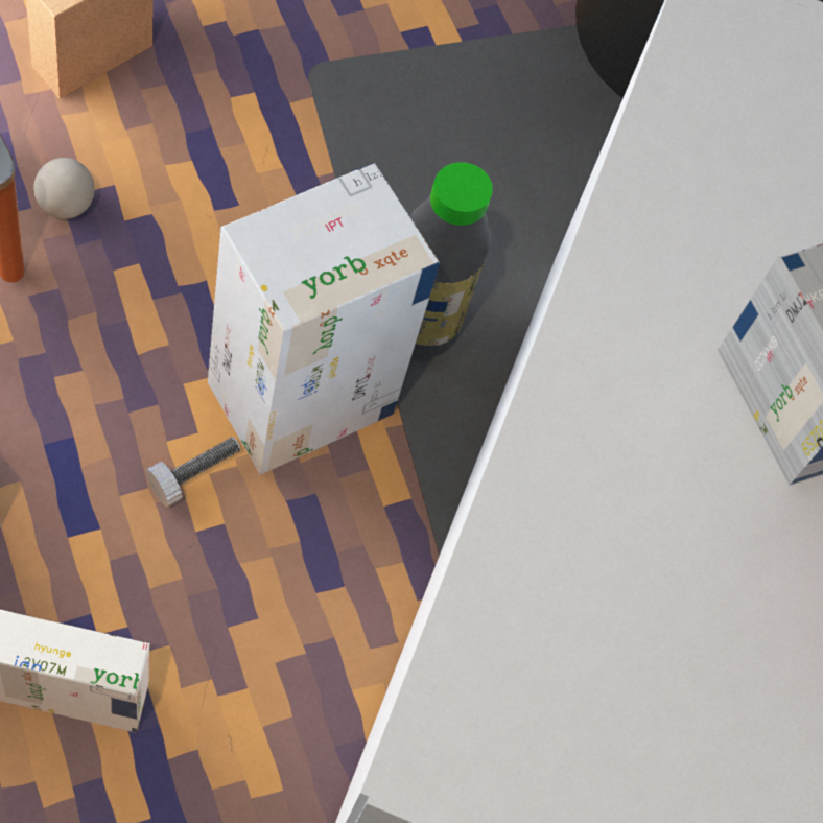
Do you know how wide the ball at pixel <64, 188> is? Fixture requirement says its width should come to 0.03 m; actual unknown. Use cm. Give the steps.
Distance from the camera ≈ 103.6 cm
Edge pixels: (43, 209), (85, 167)
Apparent size = √((85 − 43)² + (209 − 167)²) = 59 px
Focal length ≈ 1760 px
True size = distance from the camera × apparent size / focal length = 103.6 × 59 / 1760 = 3.5 cm
